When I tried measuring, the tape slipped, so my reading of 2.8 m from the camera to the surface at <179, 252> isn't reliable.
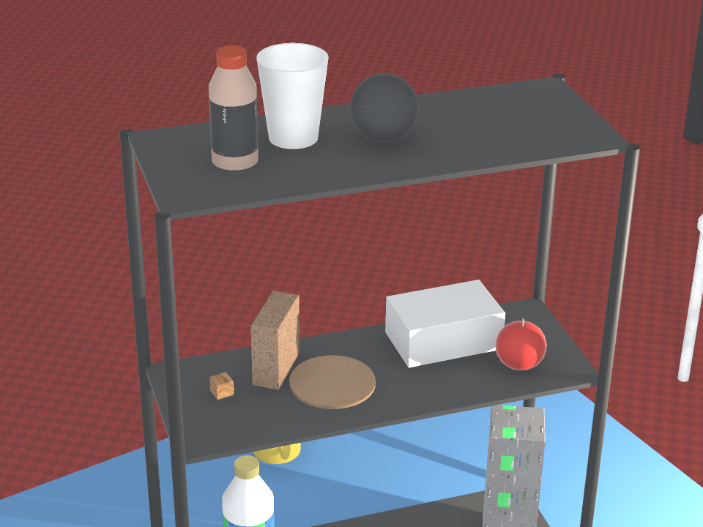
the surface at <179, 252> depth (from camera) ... 4.3 m
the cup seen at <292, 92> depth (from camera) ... 1.5 m
